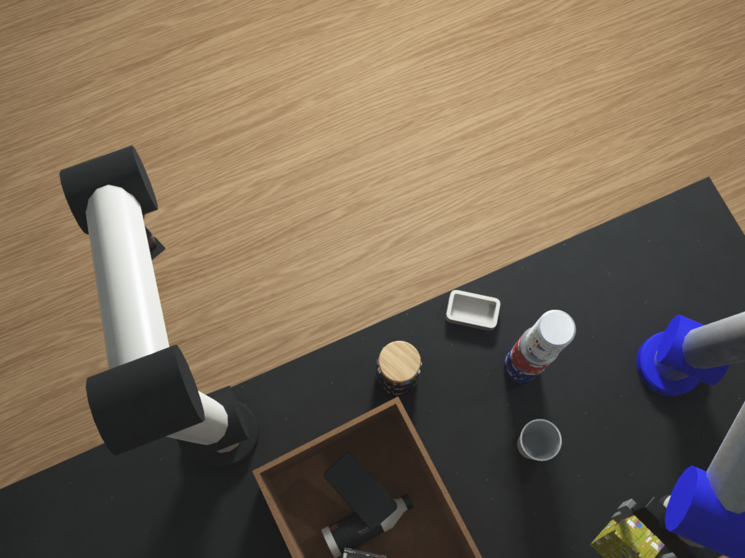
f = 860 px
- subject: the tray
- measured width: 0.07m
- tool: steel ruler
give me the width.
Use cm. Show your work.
Actual size = 7.0 cm (your figure)
No estimate is needed, so the answer is 7.0 cm.
